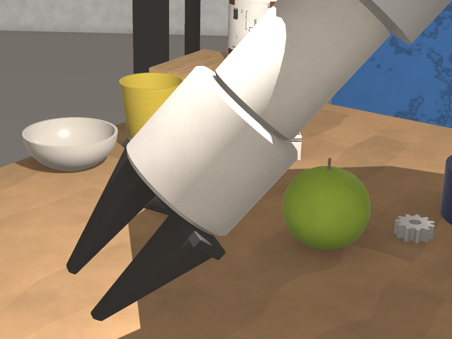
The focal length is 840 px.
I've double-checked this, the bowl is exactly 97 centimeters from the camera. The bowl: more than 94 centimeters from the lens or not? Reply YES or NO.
YES
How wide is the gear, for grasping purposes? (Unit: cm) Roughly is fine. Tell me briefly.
4 centimeters
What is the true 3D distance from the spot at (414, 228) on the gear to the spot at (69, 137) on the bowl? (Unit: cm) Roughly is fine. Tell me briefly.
I get 41 centimeters.
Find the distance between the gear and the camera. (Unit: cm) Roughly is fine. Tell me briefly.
It's 76 centimeters away.
